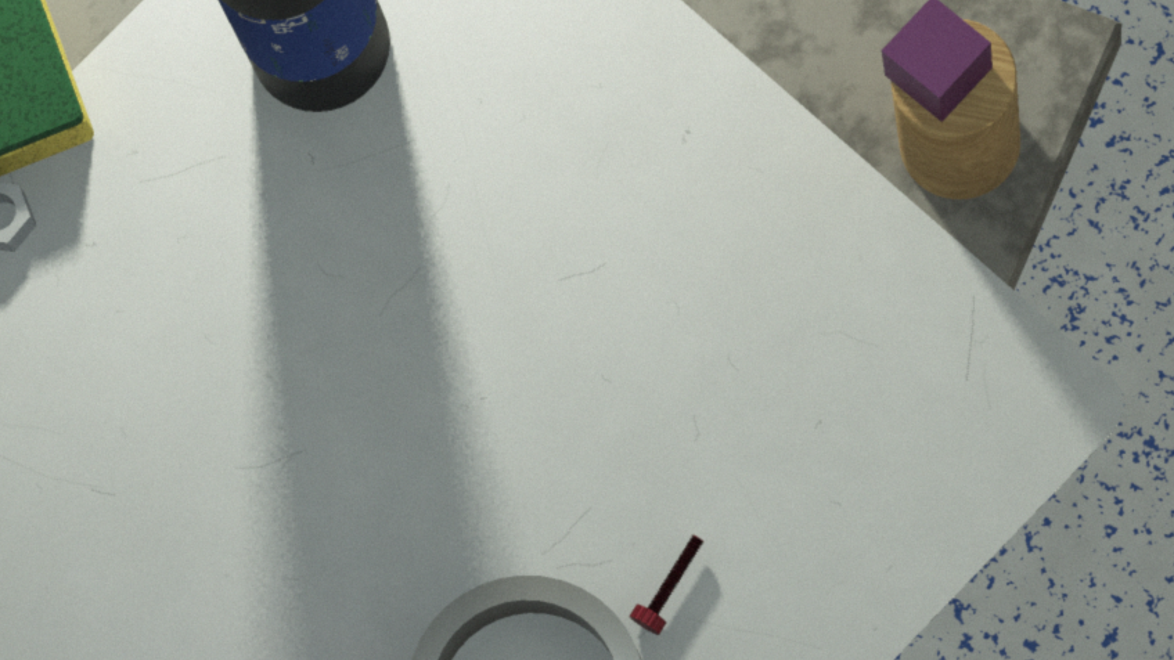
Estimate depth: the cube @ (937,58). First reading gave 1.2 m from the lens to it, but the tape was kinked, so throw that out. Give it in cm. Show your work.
Physical size ≈ 3.7 cm
Endpoints: (902, 27), (971, 89)
Size in the image = sqrt((971 - 902)^2 + (89 - 27)^2) = 93 px
Focal length ≈ 4850 px
Distance from the camera = focal length * physical size / size in the image = 4850 * 3.7 / 93 = 193.0 cm
